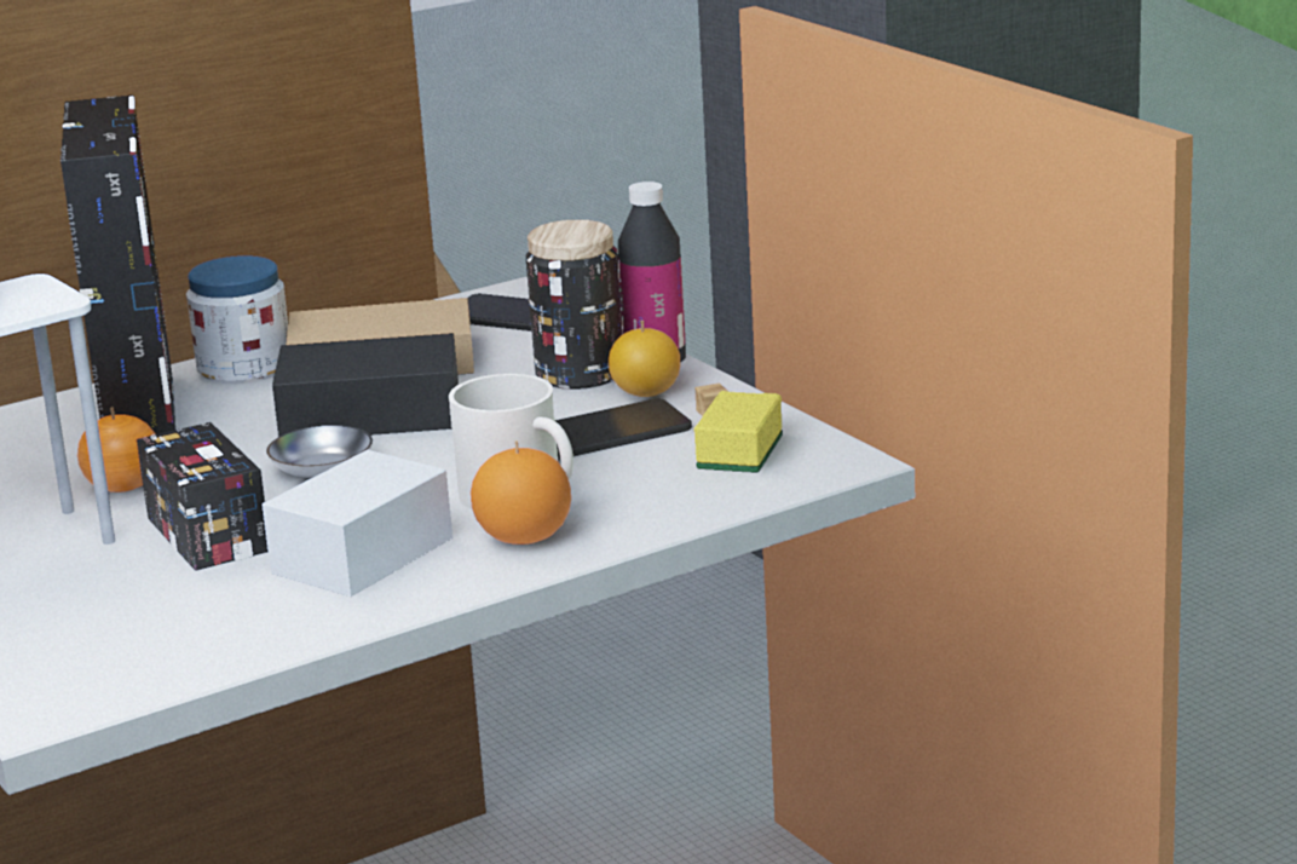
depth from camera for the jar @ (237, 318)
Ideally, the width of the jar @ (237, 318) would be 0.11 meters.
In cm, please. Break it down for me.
Physical span ≈ 8.6 cm
Endpoints: (192, 326), (285, 313)
Span in pixels = √((285 − 192)² + (326 − 313)²) = 94 px
Focal length ≈ 2530 px
Distance = focal length × physical span ÷ span in pixels = 2530 × 8.6 ÷ 94 = 231.5 cm
